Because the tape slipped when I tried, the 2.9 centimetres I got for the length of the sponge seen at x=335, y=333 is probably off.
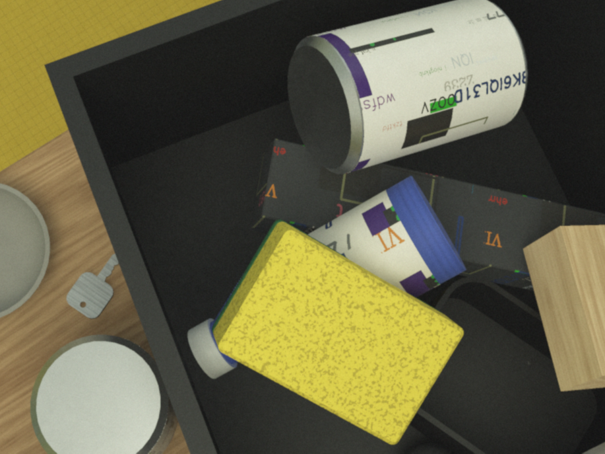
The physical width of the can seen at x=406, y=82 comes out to 7.1 centimetres.
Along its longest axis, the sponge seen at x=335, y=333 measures 10.7 centimetres.
